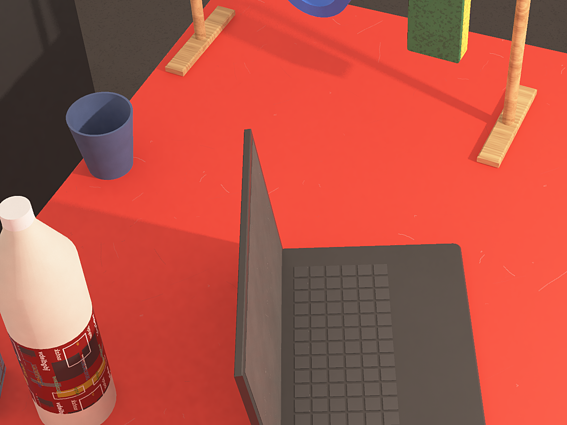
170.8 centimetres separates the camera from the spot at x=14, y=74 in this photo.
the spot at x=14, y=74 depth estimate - 170.8 centimetres
